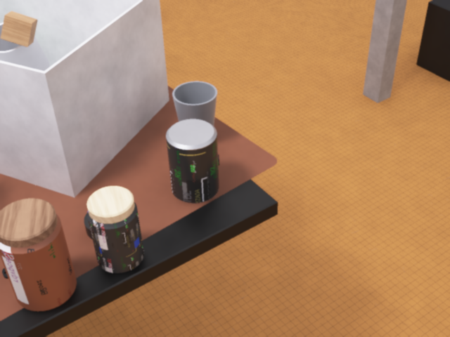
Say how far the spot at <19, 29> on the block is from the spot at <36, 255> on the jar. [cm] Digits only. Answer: 43.7
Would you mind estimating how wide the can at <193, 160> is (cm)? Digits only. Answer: 7.2
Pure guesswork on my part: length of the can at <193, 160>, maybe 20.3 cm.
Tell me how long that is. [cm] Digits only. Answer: 12.5
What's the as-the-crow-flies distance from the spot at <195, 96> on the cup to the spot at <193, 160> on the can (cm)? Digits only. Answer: 20.1
